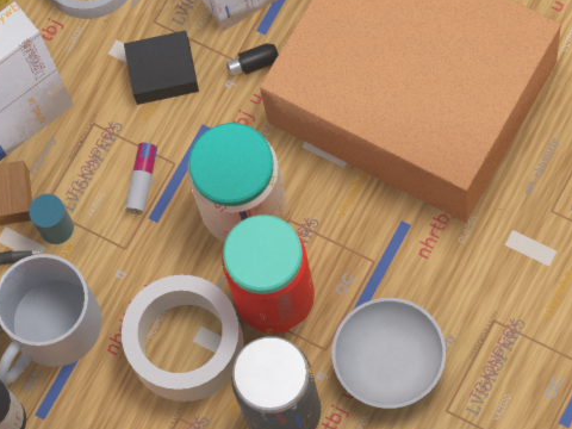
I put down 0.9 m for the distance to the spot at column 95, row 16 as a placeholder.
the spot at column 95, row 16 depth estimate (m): 2
